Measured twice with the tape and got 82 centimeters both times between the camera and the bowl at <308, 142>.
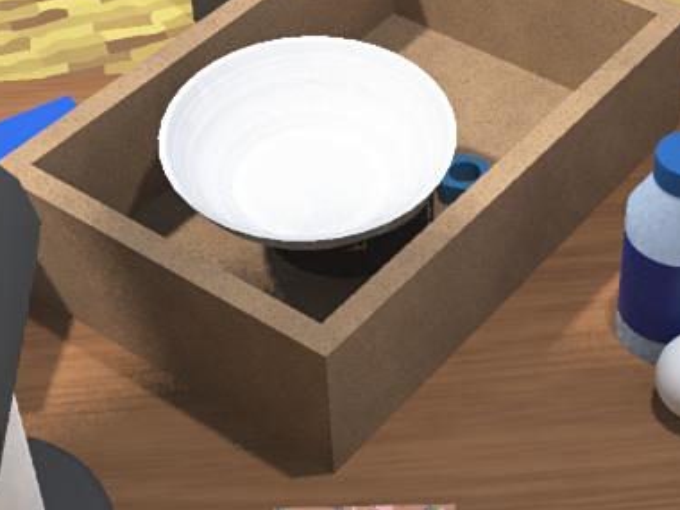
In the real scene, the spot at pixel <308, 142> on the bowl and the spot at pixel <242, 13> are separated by 8 centimeters, point to point.
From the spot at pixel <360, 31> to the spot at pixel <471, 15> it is 7 centimeters.
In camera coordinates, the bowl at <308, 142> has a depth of 82 centimeters.
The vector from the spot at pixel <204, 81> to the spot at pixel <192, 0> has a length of 17 centimeters.
